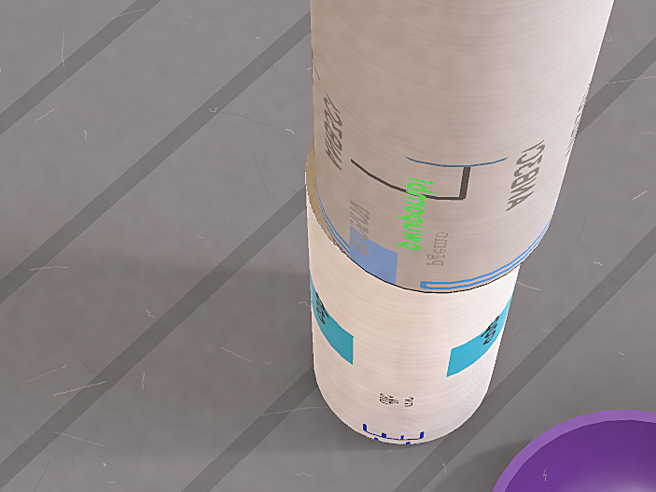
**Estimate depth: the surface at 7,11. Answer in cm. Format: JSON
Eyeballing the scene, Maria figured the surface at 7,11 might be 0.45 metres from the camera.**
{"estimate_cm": 54.3}

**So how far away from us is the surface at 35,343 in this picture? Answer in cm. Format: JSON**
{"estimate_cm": 49.7}

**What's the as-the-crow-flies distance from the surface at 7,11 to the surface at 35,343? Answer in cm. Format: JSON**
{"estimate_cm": 11.7}

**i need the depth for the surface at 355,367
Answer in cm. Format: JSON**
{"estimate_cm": 43}

